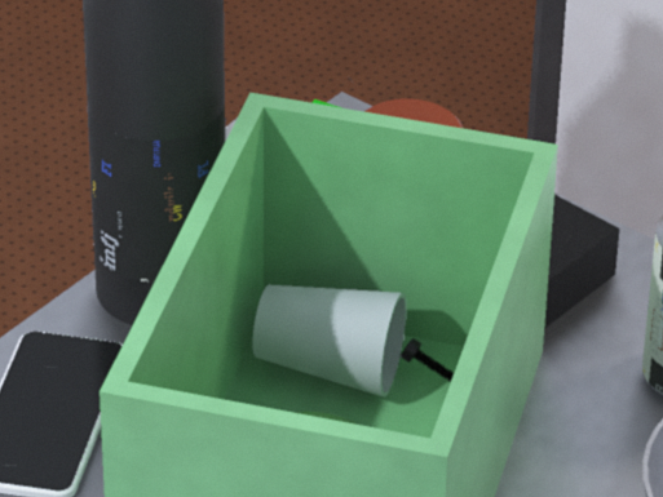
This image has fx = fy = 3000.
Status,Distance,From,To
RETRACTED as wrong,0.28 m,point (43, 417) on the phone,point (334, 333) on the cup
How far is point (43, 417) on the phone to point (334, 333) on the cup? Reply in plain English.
It's about 0.19 m.

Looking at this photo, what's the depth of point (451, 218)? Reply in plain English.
About 1.91 m.

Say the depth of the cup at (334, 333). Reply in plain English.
Somewhere near 1.9 m.

